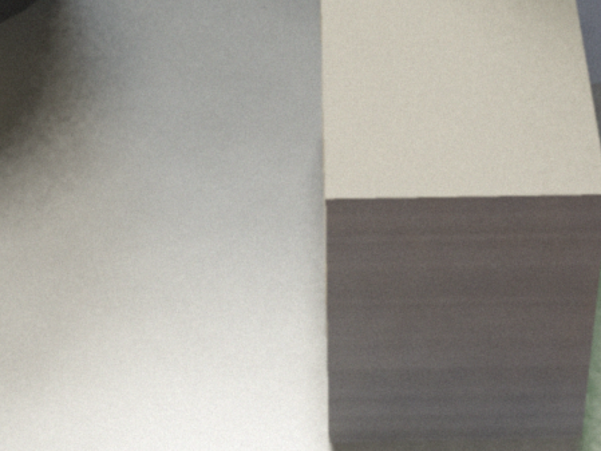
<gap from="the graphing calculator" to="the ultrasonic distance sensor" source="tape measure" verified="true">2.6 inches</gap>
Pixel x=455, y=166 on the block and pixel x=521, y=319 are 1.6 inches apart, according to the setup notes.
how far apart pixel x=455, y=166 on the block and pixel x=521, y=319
1.6 inches
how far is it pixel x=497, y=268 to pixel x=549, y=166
approx. 1 inch
